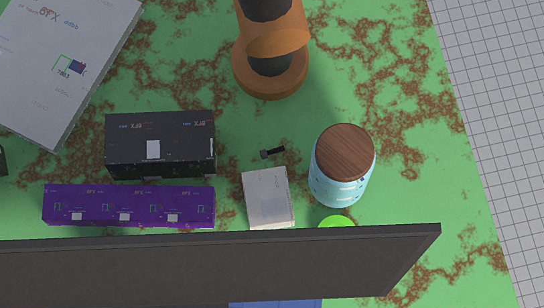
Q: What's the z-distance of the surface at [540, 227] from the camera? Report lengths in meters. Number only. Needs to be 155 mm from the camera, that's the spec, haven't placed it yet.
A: 2.133
